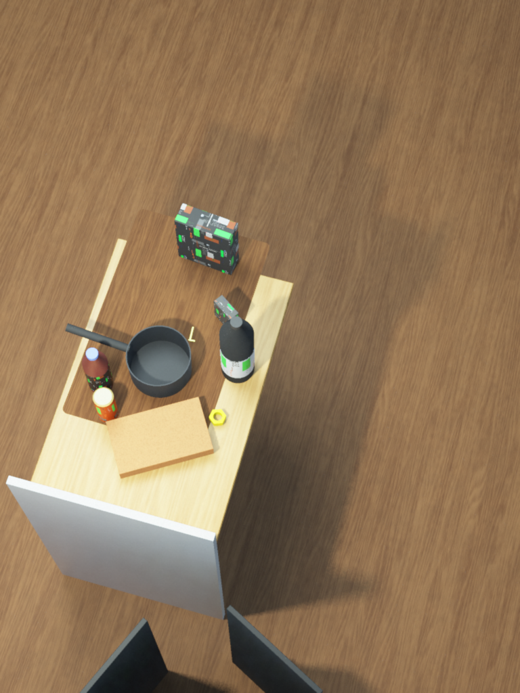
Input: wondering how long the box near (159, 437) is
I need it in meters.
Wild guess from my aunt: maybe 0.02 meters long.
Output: 0.25
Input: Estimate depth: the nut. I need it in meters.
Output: 3.48
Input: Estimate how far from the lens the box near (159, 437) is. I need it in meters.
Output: 3.42
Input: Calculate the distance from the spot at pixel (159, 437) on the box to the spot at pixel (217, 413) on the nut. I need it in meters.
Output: 0.17
